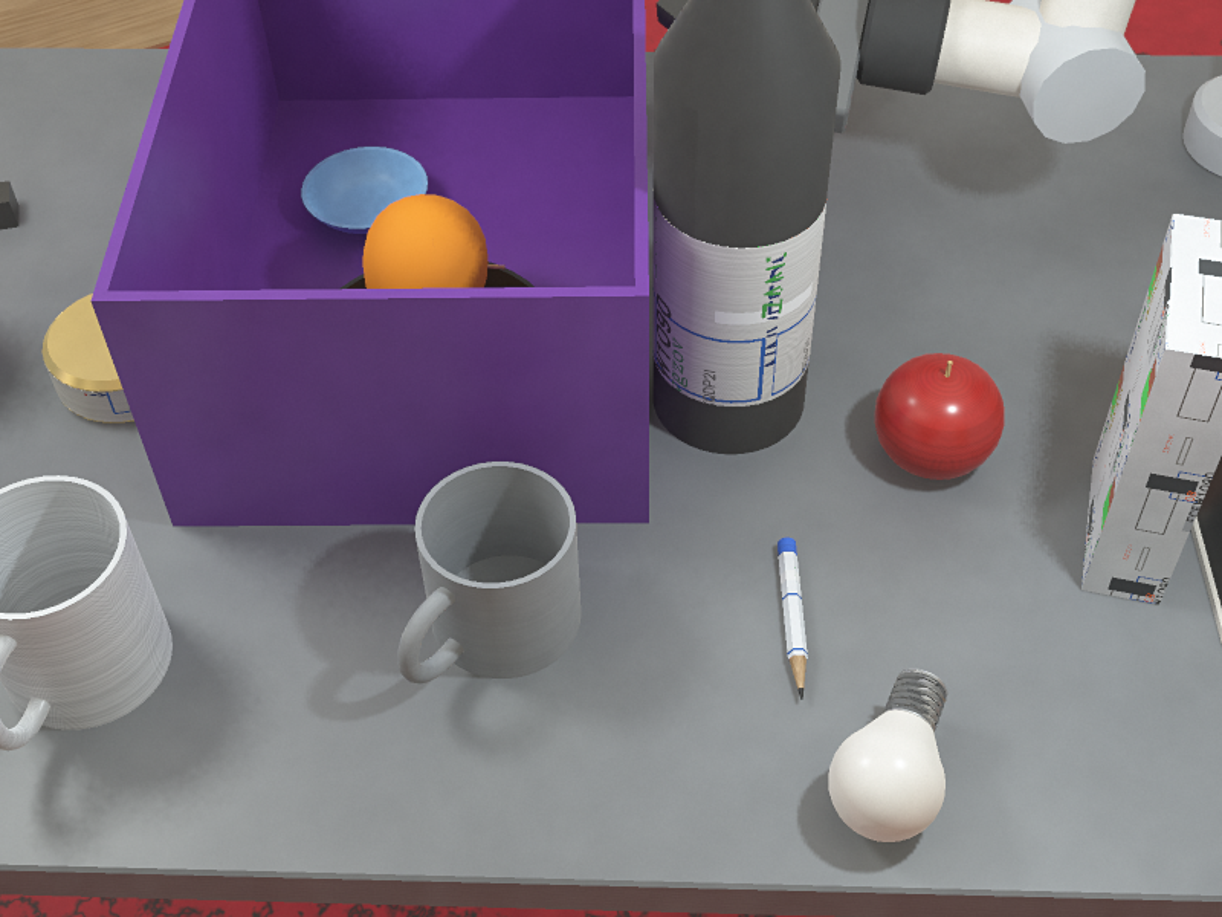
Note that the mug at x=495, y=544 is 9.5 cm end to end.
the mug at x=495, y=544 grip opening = 6.7 cm
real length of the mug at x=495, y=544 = 9.5 cm
